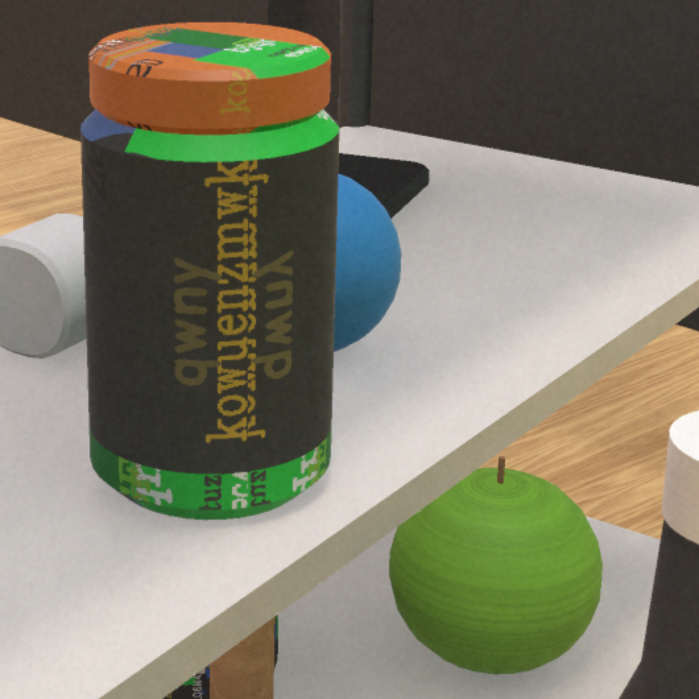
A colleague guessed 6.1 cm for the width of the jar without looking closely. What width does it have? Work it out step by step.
Depth ~ 40.3 cm
Edge pixels: (85, 271), (335, 271)
Size in pixels = 335 - 85 = 250 px
Focal length ~ 1660 px
Physical size = depth * size in pixels / focal length = 40.3 * 250 / 1660 = 6.1 cm
